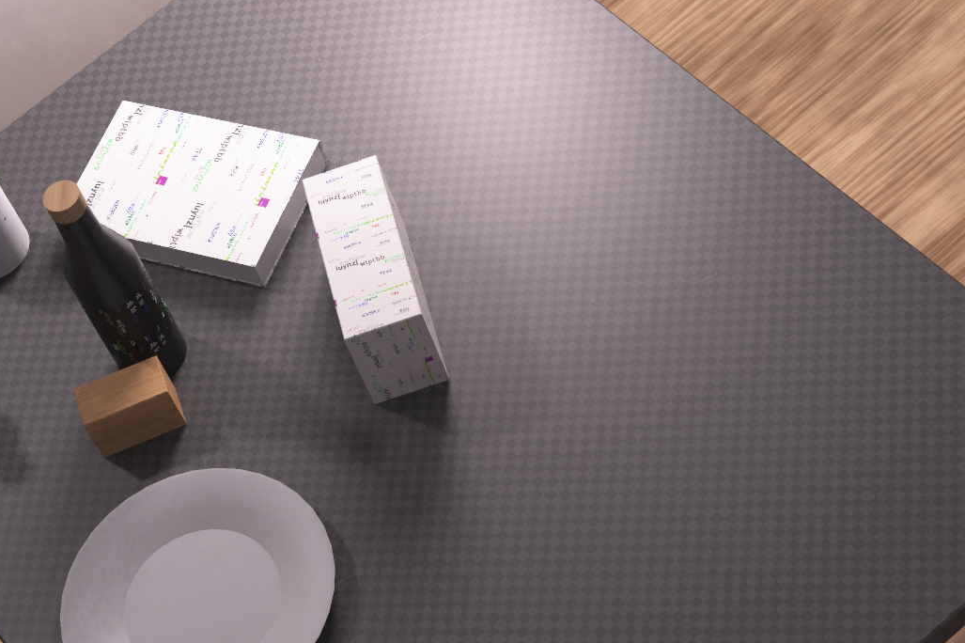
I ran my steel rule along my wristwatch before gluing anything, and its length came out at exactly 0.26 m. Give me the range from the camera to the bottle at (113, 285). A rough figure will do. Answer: 2.2 m
